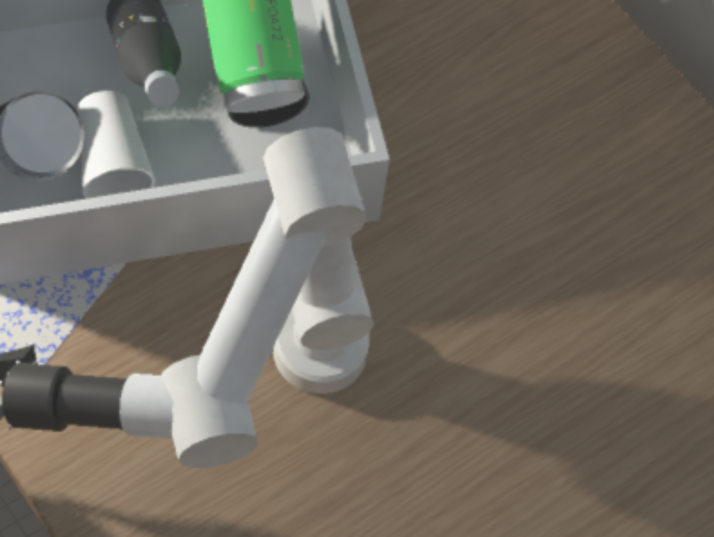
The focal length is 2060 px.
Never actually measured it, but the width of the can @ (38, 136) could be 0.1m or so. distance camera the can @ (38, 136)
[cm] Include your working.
Physical size ≈ 8.4 cm
Edge pixels: (8, 105), (70, 167)
Size in the image = √((70 − 8)² + (167 − 105)²) = 88 px
Distance from the camera = focal length × physical size / size in the image = 2060 × 8.4 / 88 = 196.6 cm
